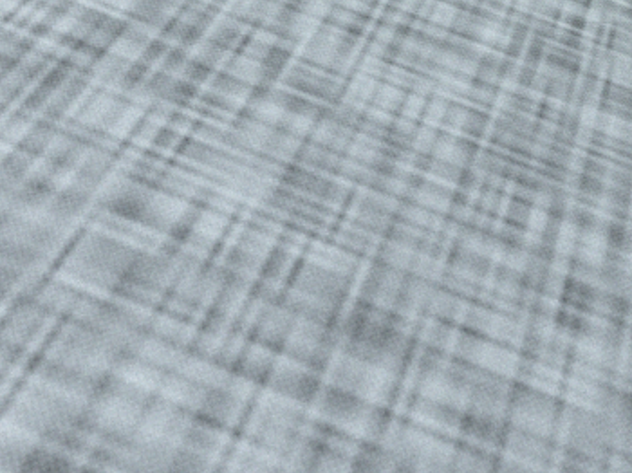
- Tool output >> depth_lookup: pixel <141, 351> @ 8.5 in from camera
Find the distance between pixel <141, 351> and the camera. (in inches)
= 8.5
